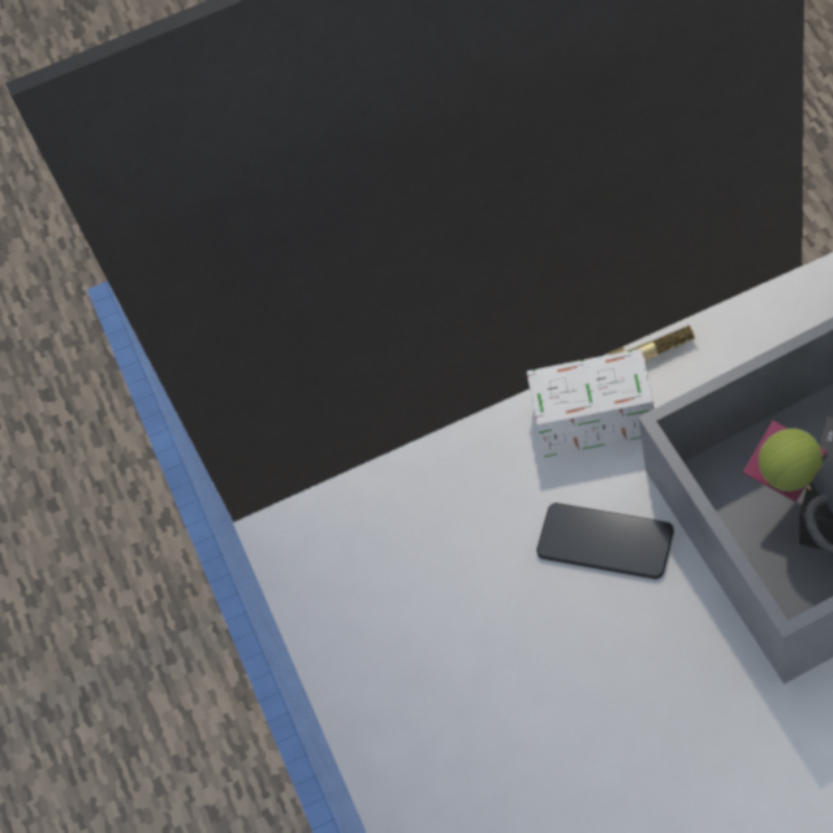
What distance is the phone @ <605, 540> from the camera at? Around 221 centimetres.
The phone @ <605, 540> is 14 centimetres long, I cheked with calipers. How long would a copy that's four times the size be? It works out to 56 centimetres.
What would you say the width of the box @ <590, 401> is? 13 centimetres
